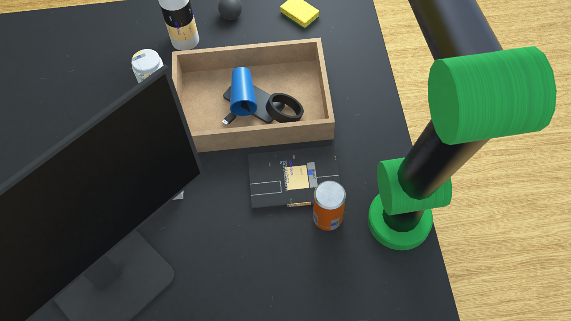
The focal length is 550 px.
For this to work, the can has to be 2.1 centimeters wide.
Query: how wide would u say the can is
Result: In reality, the can is 6.2 centimeters wide.
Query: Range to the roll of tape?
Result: The distance between the lens and the roll of tape is 136.7 centimeters.
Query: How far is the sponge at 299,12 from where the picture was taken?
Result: Seen from the camera, the sponge at 299,12 lies at a depth of 150.2 centimeters.
